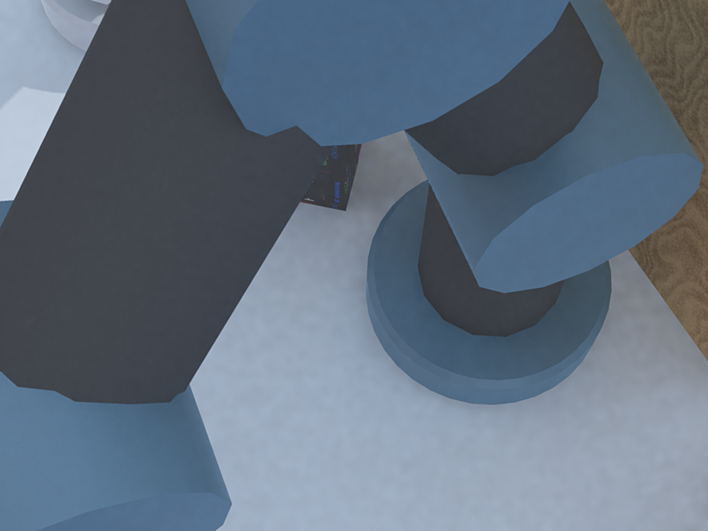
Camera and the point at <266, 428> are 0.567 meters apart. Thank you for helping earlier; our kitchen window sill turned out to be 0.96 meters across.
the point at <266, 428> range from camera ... 0.567 meters
